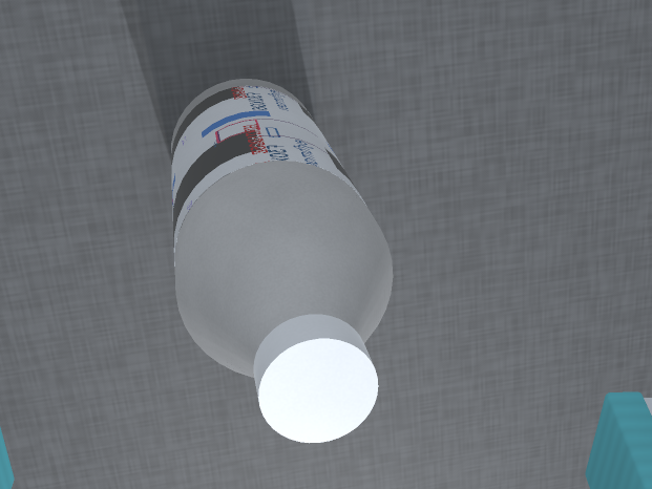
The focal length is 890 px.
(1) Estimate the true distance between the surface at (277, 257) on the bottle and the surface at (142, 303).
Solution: 19.9 centimeters.
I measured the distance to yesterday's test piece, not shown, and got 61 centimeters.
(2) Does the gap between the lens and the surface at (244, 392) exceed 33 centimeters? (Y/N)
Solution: Y.
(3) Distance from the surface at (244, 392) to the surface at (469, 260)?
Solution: 13.4 centimeters.
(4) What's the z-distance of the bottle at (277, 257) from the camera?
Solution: 24.4 centimeters.
